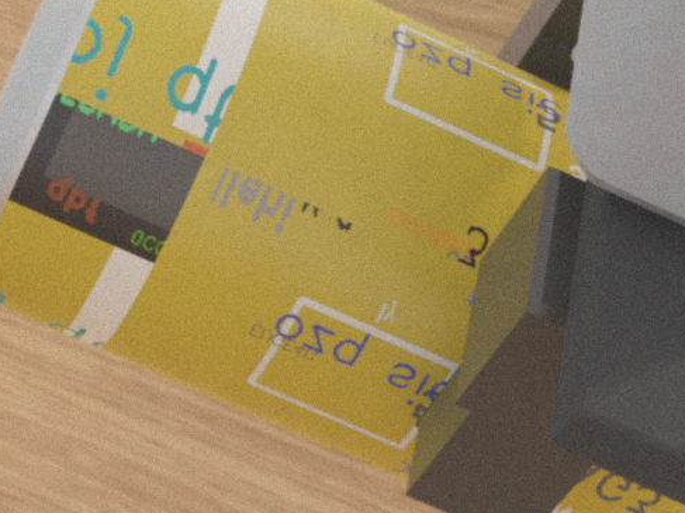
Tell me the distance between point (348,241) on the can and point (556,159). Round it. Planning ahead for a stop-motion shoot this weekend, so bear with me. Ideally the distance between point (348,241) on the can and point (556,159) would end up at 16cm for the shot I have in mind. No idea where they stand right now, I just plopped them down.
3cm
